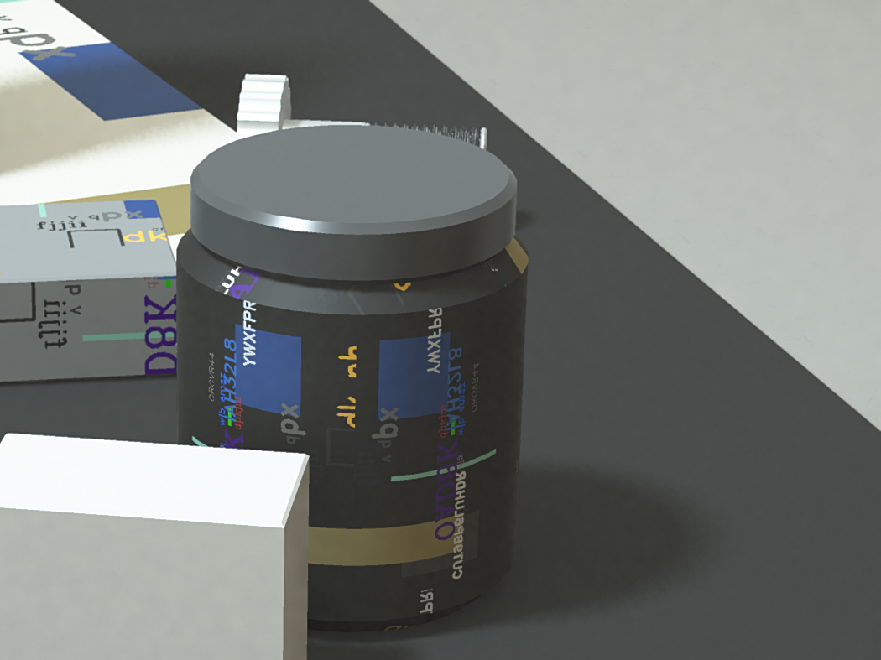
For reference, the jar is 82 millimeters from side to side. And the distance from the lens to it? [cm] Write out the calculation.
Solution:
Actual span ≈ 8.2 cm, as given
Edges: (177, 378), (523, 378)
Span in the image = 523 - 177 = 346 px
Focal length ≈ 2920 px
Depth = focal length · actual span / span in the image = 2920 · 8.2 / 346 = 69.2 cm
